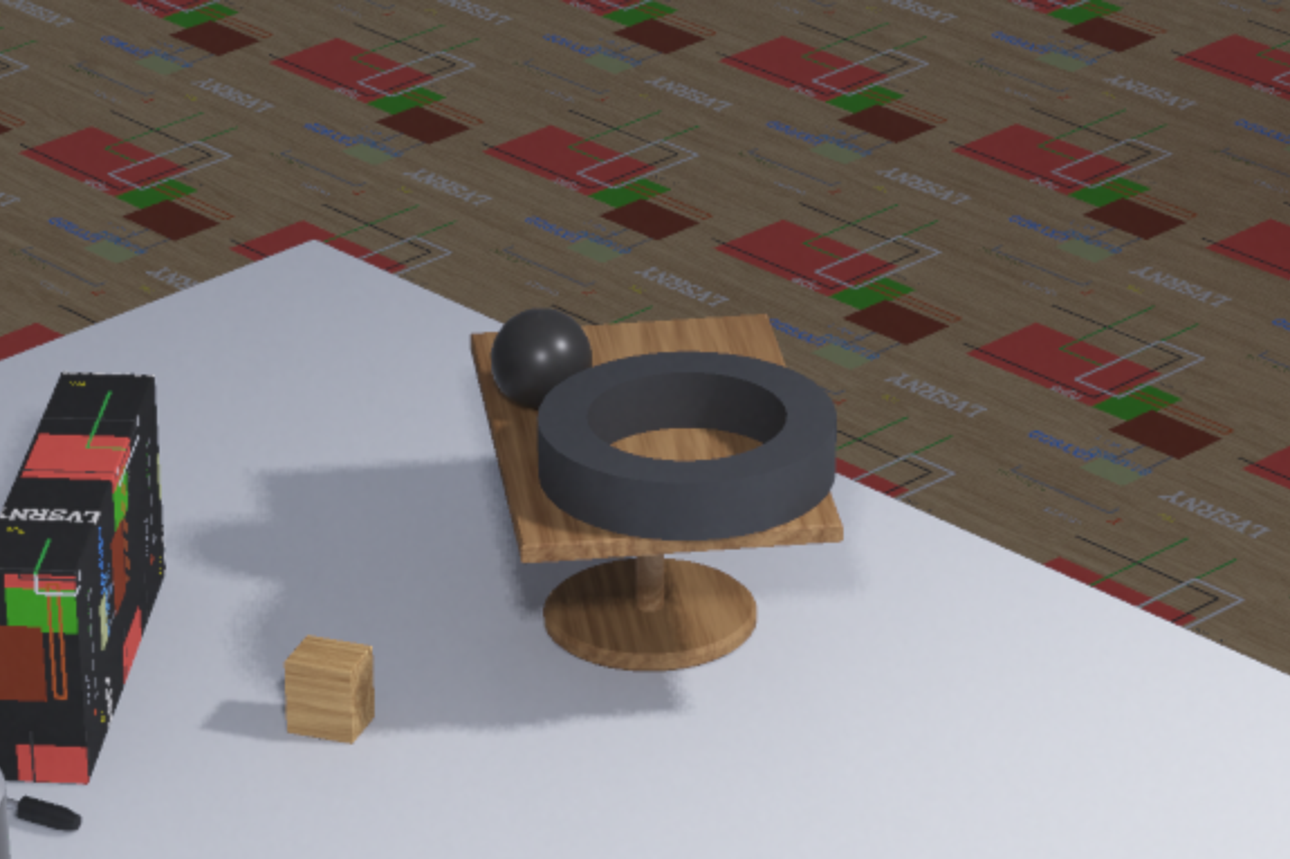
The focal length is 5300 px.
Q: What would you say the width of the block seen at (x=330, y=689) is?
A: ~0.03 meters
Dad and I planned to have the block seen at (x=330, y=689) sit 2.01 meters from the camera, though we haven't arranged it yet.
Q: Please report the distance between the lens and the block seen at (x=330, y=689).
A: ~2.02 meters
